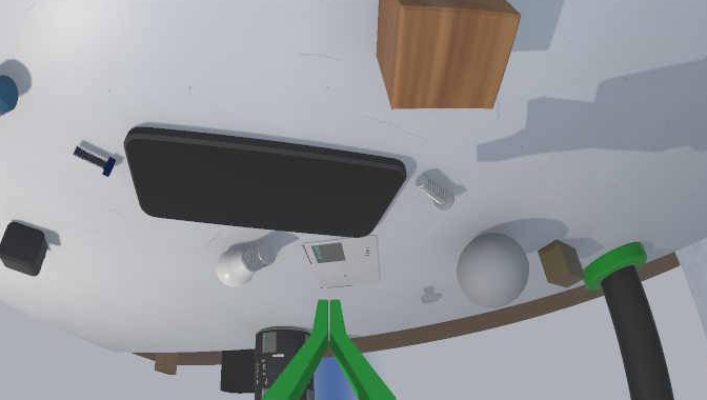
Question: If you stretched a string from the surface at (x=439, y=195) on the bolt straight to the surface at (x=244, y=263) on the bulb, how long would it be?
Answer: About 13.4 centimeters.

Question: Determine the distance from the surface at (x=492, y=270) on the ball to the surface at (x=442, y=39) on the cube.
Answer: My estimate is 17.9 centimeters.

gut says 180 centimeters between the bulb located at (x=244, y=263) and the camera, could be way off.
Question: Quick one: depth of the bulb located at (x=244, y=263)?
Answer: The depth is 23.3 centimeters.

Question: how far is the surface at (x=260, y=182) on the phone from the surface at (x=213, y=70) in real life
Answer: I get 6.7 centimeters.

